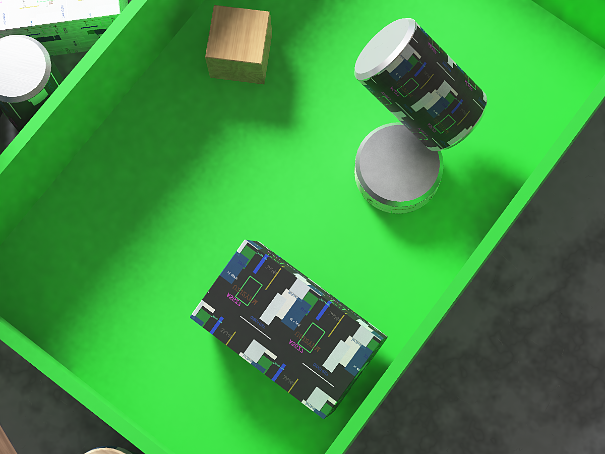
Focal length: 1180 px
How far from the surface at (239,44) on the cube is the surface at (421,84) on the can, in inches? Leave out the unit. 7.7
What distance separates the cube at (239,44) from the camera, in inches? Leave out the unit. 44.8
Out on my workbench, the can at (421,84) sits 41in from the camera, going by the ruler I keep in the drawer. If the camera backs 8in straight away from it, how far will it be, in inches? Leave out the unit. 49
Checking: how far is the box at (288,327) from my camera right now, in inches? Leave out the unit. 41.2
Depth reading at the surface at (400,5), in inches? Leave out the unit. 47
